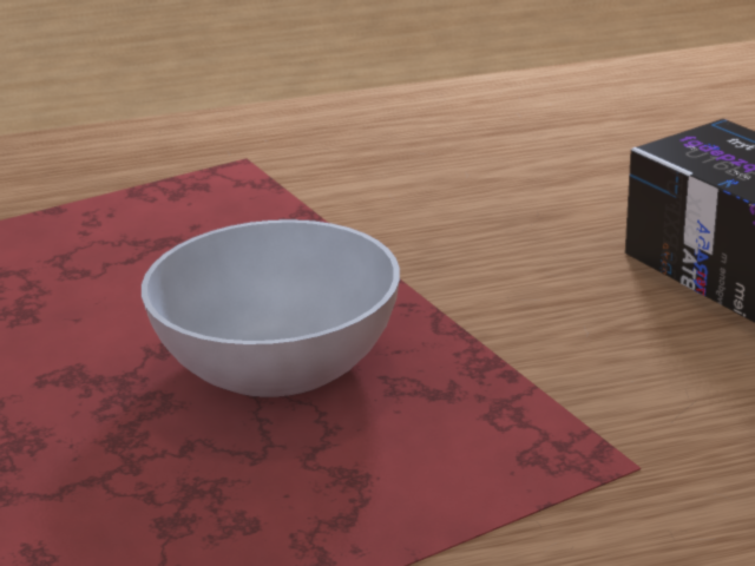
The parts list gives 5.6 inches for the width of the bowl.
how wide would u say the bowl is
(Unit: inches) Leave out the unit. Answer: 5.6
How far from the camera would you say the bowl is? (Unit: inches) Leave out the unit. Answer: 34.6
